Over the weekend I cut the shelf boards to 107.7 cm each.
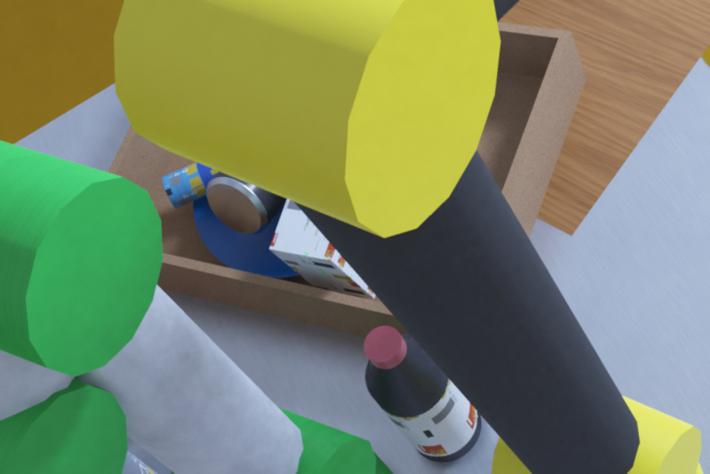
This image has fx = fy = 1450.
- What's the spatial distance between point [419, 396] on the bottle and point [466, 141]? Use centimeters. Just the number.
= 54.8
